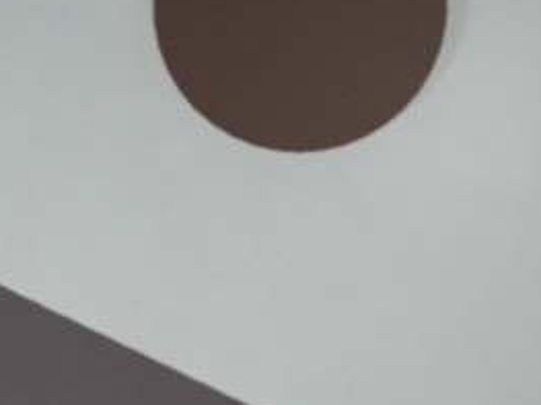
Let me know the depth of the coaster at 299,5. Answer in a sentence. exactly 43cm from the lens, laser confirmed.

The distance between the lens and the coaster at 299,5 is 43cm.

